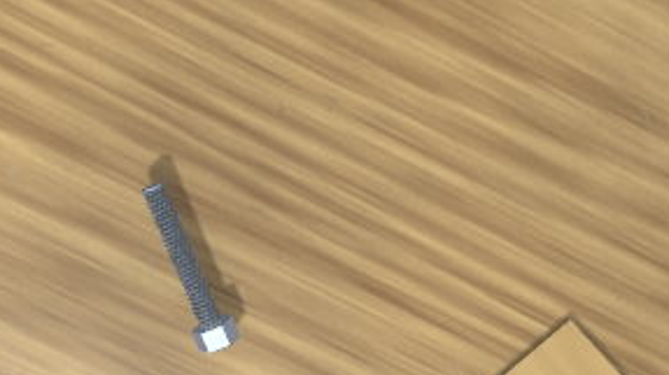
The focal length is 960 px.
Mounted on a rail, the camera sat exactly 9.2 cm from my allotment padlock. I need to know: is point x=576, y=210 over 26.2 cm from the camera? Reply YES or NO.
NO
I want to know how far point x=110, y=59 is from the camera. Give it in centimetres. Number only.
18.5
